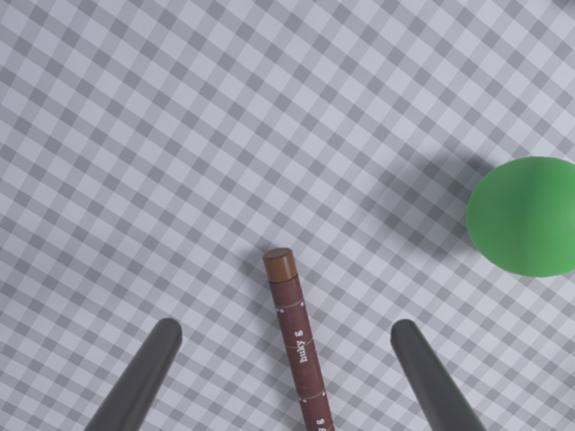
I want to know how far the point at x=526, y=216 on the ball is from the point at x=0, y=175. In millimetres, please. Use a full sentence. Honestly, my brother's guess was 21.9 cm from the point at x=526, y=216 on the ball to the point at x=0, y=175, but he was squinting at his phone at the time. The straight-line distance between the point at x=526, y=216 on the ball and the point at x=0, y=175 is 252 mm.
